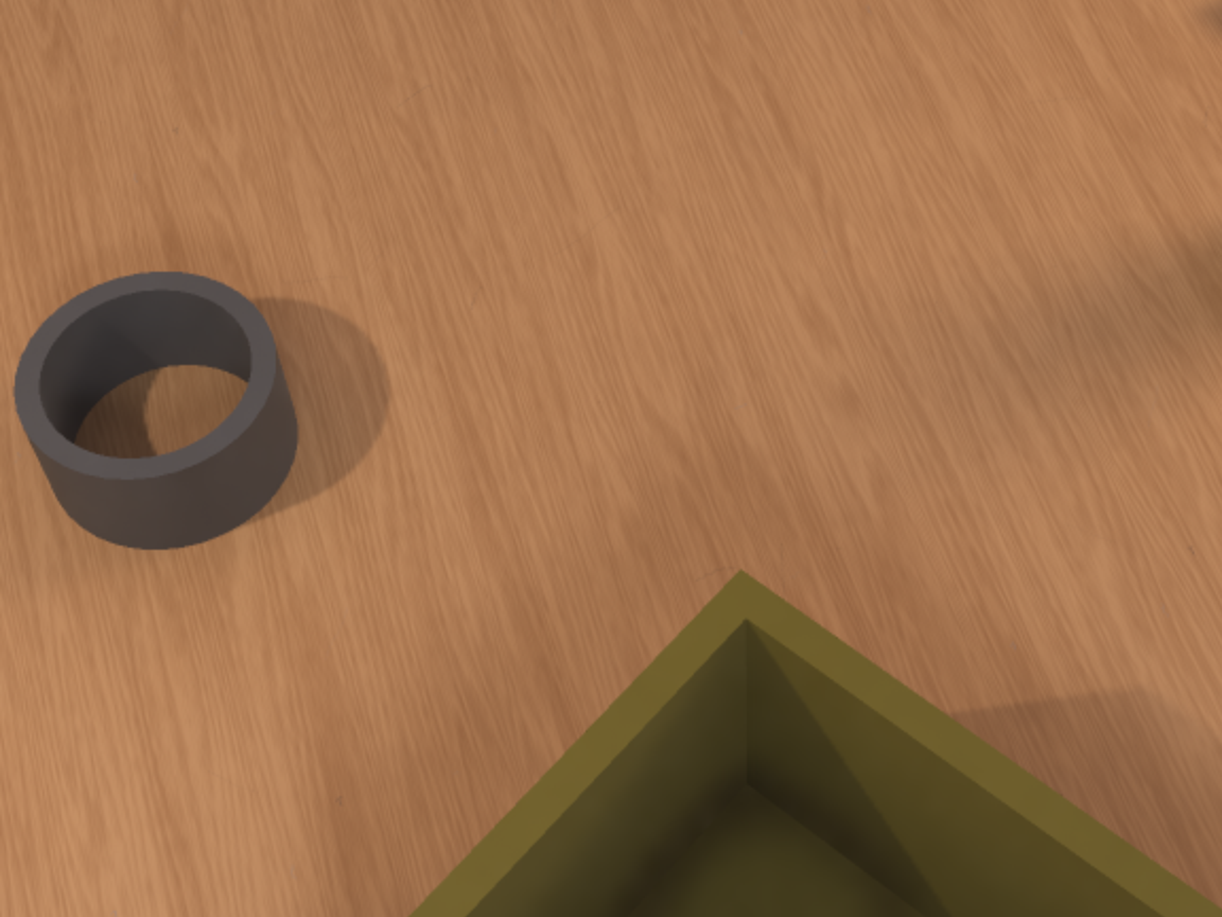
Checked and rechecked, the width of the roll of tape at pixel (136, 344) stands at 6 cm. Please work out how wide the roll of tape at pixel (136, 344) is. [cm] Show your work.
Physical size = 6.0 cm (from the question)
Answer: 6.0 cm
